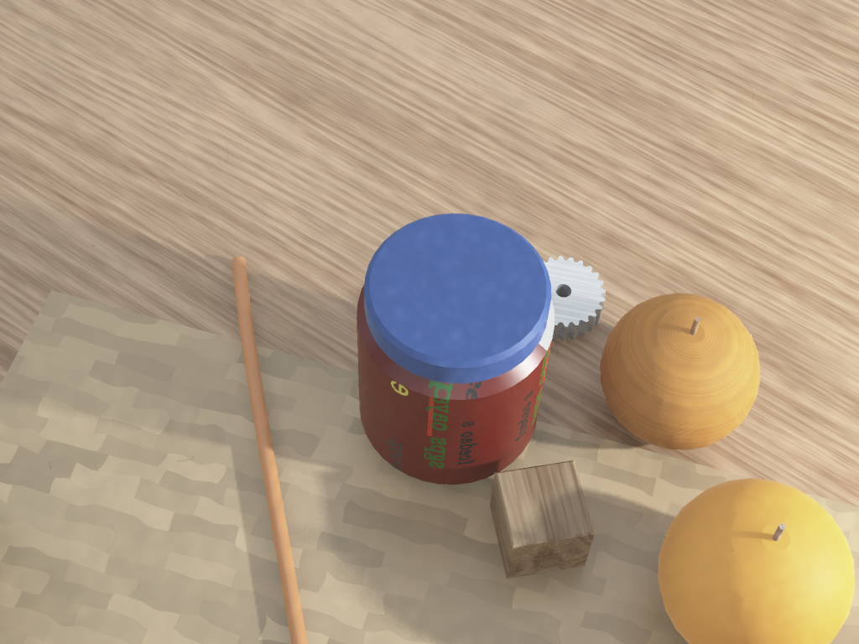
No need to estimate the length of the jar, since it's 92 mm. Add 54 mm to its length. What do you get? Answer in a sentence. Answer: Going by the figure you gave, it's 146 mm.
